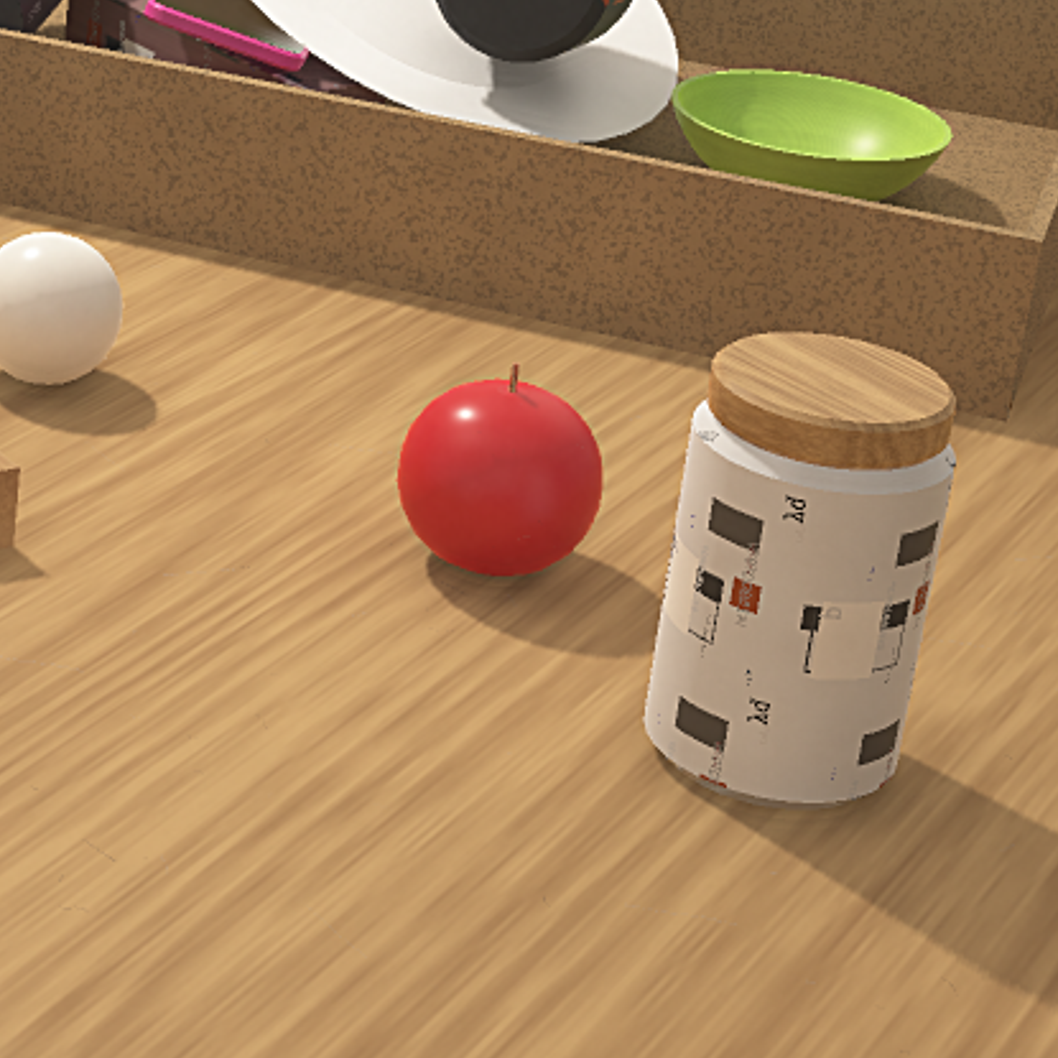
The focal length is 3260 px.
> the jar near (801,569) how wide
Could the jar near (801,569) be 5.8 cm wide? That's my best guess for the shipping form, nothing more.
7.5 cm
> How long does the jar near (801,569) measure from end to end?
14.1 cm
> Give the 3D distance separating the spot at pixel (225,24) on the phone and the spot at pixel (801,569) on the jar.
55.7 cm
